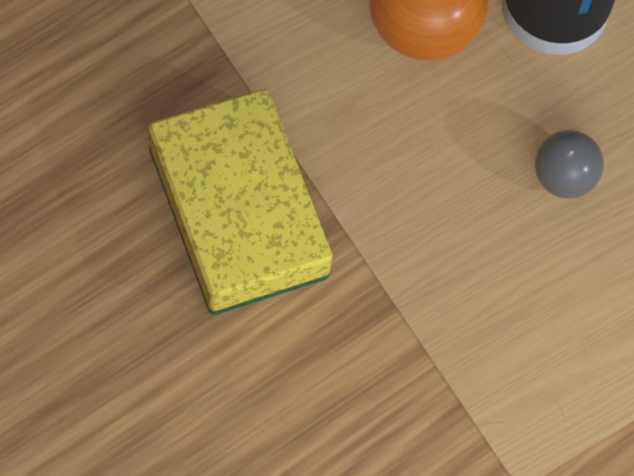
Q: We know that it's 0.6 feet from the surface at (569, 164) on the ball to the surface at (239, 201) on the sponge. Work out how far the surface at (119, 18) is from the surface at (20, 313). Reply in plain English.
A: 0.6 feet
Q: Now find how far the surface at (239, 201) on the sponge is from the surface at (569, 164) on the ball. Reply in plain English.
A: According to the information above, 0.6 feet.
